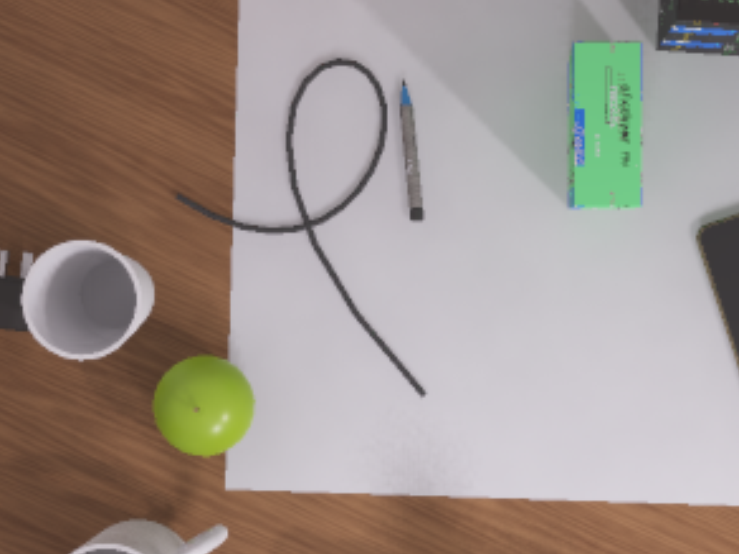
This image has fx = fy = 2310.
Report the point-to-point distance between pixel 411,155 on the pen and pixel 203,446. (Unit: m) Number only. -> 0.22
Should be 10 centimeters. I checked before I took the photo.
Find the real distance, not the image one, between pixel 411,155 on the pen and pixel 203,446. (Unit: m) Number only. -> 0.1
